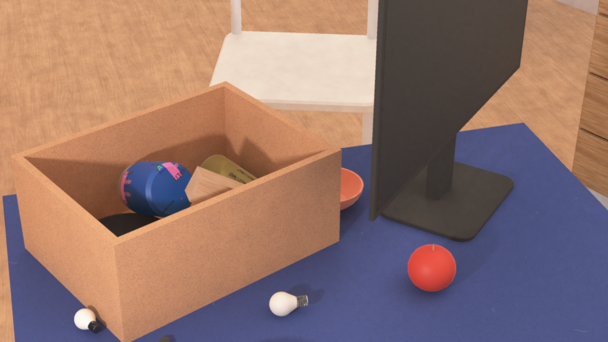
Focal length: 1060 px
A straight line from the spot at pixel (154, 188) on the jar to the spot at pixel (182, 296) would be 18 centimeters long.
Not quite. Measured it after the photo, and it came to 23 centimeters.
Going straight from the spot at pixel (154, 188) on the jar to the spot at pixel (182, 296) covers 23 centimeters.
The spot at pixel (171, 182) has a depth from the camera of 206 centimeters.
